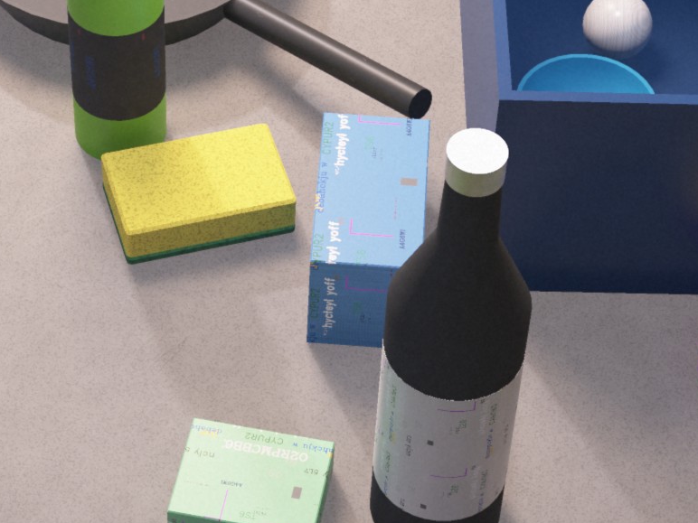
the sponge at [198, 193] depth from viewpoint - 1.53m
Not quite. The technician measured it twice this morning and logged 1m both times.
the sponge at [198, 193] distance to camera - 1m
